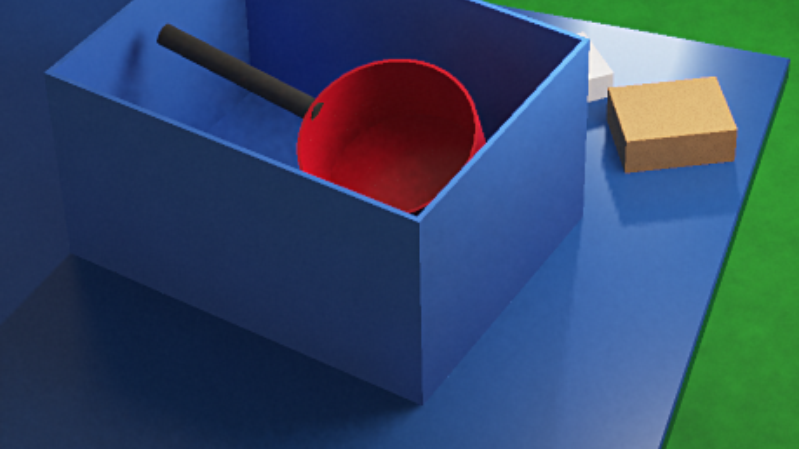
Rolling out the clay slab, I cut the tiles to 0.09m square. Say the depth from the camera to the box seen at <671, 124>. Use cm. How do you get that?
Real size ~ 12.4 cm
Opposite edges: (611, 131), (732, 117)
Size in the image = sqrt((732 - 611)**2 + (131 - 117)**2) = 122 px
Focal length ~ 2290 px
Distance from the camera = focal length * real size / size in the image = 2290 * 12.4 / 122 = 232.8 cm
